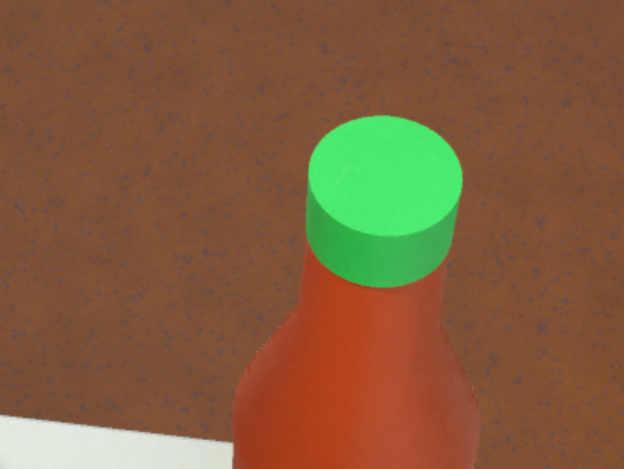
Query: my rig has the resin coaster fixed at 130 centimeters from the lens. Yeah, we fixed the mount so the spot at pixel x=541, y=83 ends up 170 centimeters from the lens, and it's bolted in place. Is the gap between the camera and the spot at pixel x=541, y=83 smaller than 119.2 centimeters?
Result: No.
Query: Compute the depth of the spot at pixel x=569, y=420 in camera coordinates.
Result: Around 145.7 centimeters.
